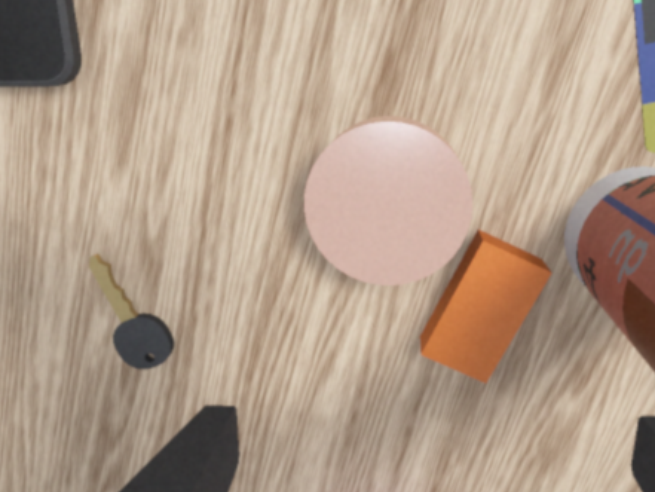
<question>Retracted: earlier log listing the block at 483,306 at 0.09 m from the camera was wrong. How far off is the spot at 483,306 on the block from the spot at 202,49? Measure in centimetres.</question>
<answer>12.9</answer>
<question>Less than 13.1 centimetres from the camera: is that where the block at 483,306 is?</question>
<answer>nope</answer>
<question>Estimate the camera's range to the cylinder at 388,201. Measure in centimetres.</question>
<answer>17.8</answer>
